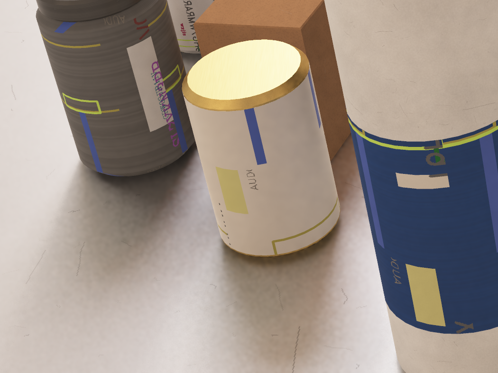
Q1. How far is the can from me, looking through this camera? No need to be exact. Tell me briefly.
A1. The distance between the lens and the can is 37 inches.

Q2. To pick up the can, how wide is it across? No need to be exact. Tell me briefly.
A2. The width of the can is 3 inches.

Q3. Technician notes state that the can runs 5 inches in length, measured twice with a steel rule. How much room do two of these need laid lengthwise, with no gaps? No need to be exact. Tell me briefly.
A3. Going by the figure you gave, it's 10 inches.

